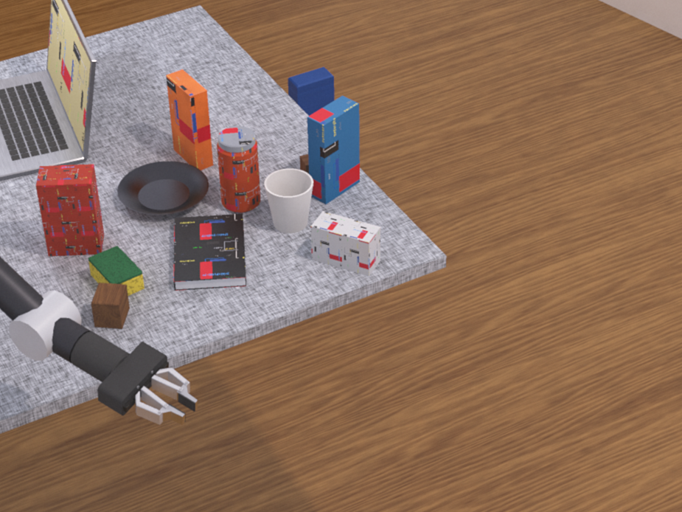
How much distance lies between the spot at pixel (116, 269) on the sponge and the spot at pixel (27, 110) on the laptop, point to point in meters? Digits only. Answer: 0.6
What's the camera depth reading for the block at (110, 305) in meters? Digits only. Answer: 2.45
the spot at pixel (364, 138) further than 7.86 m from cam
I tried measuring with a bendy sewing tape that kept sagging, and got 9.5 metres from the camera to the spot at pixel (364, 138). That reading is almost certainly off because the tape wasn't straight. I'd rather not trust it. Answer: no
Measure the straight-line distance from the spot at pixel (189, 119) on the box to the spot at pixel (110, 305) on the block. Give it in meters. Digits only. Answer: 0.47
